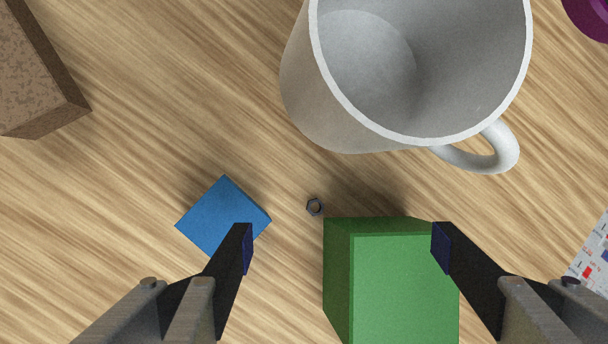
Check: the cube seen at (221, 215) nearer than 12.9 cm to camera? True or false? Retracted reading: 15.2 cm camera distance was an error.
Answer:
false
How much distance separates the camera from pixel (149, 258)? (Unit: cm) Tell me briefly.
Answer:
Roughly 20.6 cm.
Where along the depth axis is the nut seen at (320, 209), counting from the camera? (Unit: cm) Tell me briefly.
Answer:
The camera is 22 cm from the nut seen at (320, 209).
